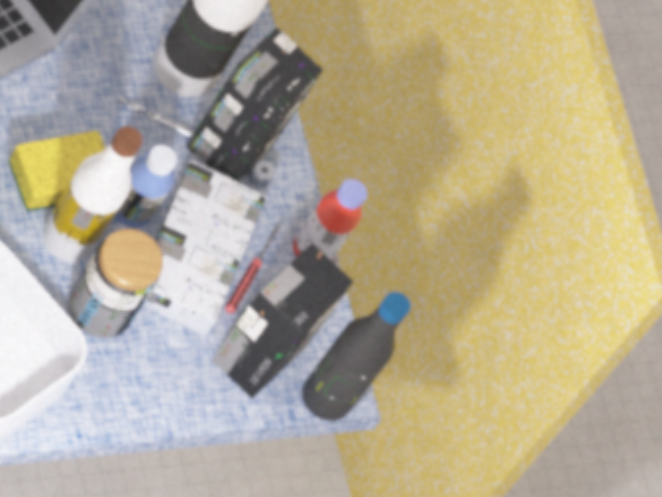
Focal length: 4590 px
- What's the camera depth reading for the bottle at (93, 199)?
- I'd say 4.92 metres.
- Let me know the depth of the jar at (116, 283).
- 4.9 metres from the camera.
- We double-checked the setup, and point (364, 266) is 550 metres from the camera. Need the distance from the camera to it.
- That 550 metres doesn't fit this picture. I'd estimate 5.64 metres.
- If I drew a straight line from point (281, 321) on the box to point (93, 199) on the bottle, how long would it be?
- Just about 0.24 metres.
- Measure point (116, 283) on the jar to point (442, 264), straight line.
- Somewhere around 0.64 metres.
